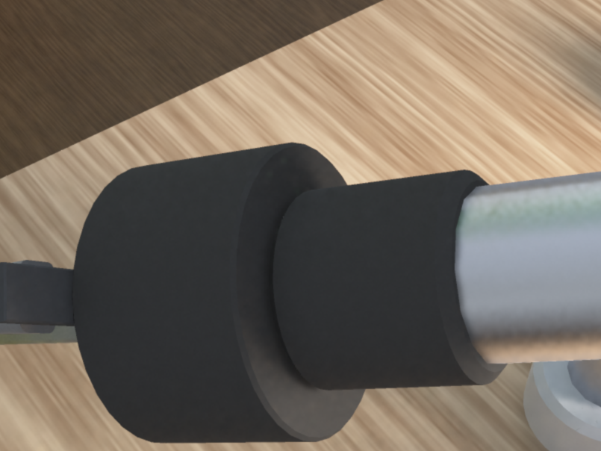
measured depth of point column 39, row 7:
199.5 centimeters
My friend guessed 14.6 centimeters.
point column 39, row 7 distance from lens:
199.5 centimeters
